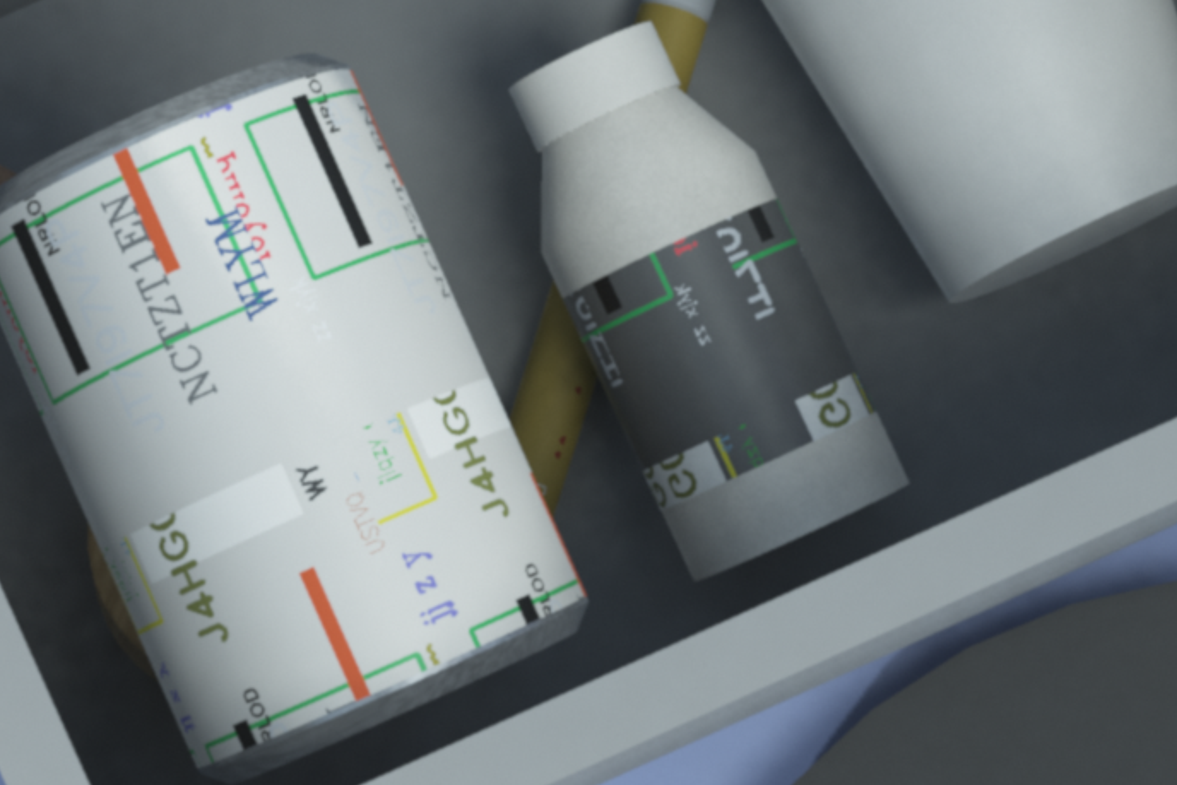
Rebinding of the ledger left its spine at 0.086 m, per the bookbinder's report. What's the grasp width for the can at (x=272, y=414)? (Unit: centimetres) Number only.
7.2
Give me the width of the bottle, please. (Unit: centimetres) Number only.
4.4
